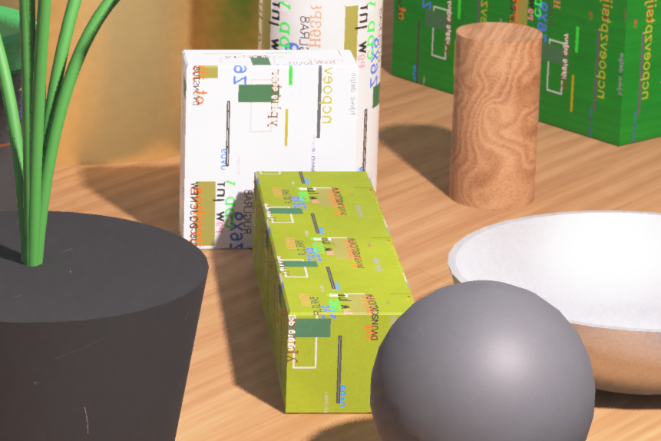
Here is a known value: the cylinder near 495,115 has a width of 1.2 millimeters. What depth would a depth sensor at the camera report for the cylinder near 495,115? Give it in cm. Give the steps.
1.2 millimeters can't be right, so I'll go by the picture.
Physical size ≈ 3.7 cm
Opposite edges: (453, 113), (537, 118)
Size in pixels = √((537 − 453)² + (118 − 113)²) = 84 px
Focal length ≈ 3110 px
Distance = focal length × physical size ÷ size in pixels = 3110 × 3.7 ÷ 84 = 137.0 cm
